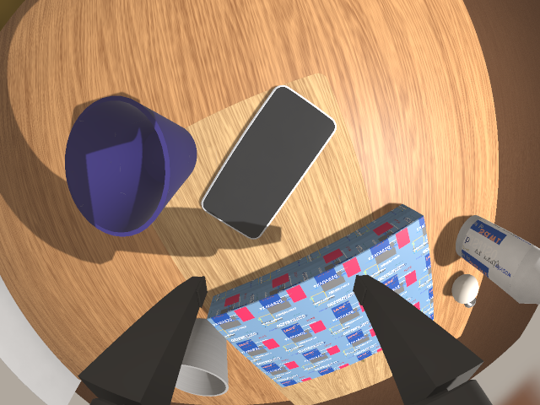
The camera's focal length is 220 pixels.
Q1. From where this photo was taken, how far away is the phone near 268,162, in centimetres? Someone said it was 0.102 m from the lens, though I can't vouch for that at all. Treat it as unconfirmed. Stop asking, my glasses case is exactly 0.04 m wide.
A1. 20.2 centimeters

